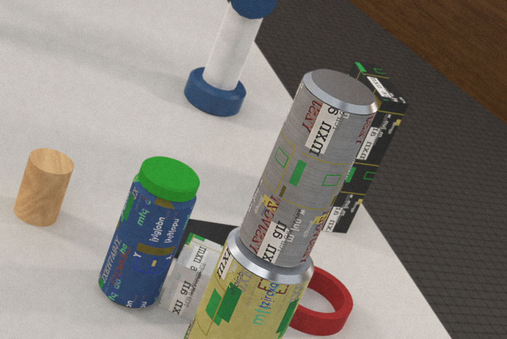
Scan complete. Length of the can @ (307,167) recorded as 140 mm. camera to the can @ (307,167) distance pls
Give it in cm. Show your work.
Physical span ≈ 14.0 cm (as stated)
Endpoints: (267, 263), (348, 75)
Span in the image = √((348 − 267)² + (263 − 75)²) = 205 px
Focal length ≈ 1110 px
Distance = focal length × physical span ÷ span in the image = 1110 × 14.0 ÷ 205 = 75.8 cm
